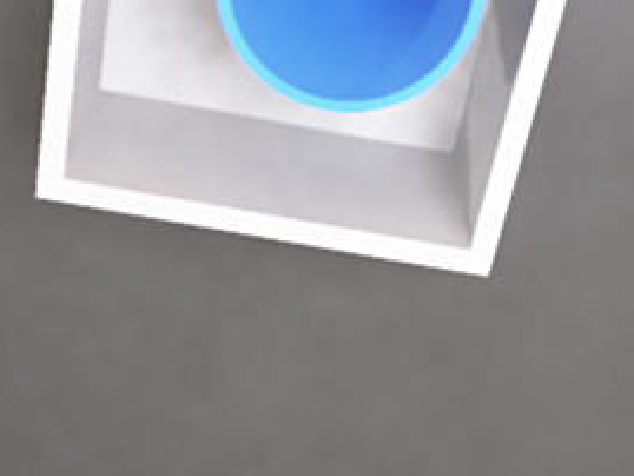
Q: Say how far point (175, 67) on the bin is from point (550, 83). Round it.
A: 12 cm
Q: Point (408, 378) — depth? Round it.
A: 50 cm
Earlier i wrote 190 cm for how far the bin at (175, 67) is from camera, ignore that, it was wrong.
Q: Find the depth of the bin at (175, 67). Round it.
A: 45 cm
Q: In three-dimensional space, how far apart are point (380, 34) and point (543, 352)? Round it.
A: 15 cm
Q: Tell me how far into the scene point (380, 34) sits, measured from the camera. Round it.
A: 40 cm
